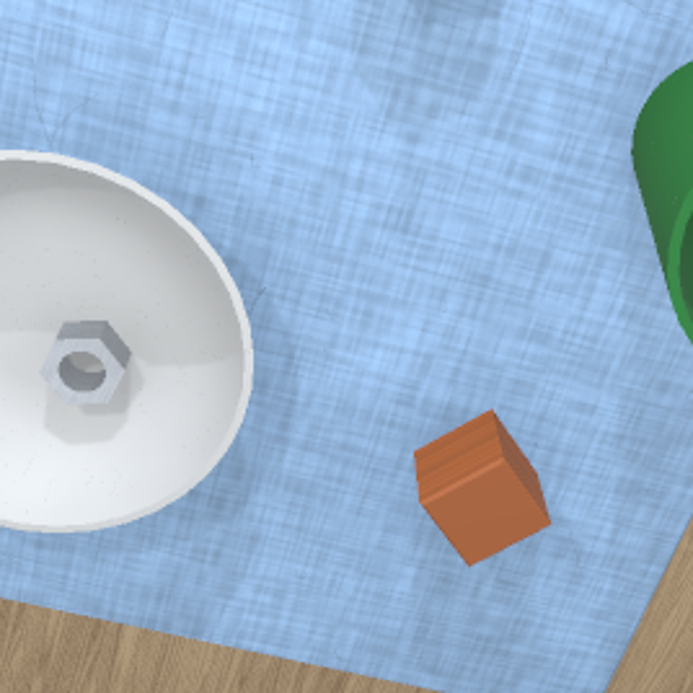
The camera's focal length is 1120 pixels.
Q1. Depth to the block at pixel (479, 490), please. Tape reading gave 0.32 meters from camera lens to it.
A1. 0.32 meters

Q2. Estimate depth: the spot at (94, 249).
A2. 0.311 meters

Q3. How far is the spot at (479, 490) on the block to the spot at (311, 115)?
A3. 0.115 meters

